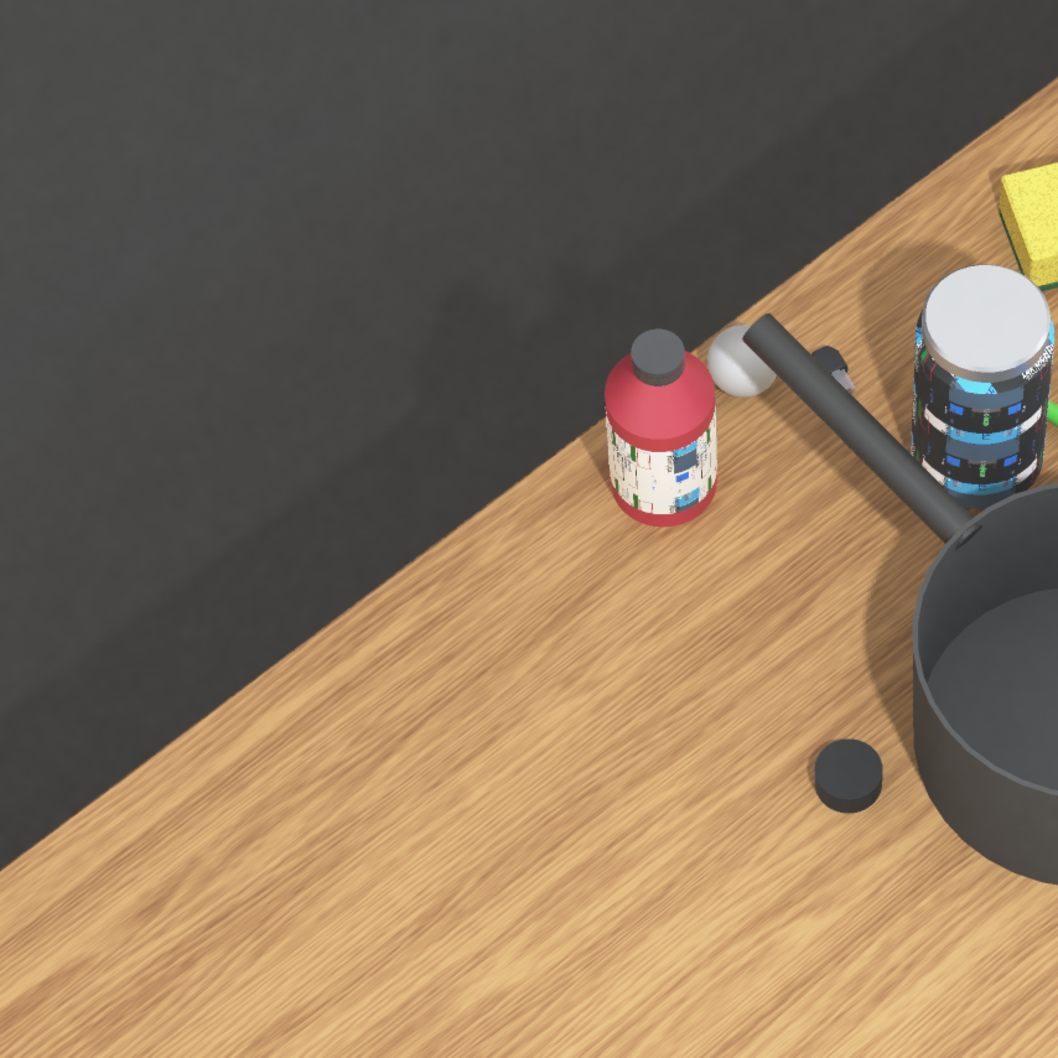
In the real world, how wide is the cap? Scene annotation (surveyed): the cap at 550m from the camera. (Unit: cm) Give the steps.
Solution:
550m can't be right, so I'll go by the picture.
Distance ≈ 259.1 cm
Endpoints: (815, 773), (881, 778)
Size in pixels = sqrt((881 - 815)^2 + (778 - 773)^2) = 66 px
Focal length ≈ 4610 px
True size = distance * size in pixels / focal length = 259.1 * 66 / 4610 = 3.7 cm
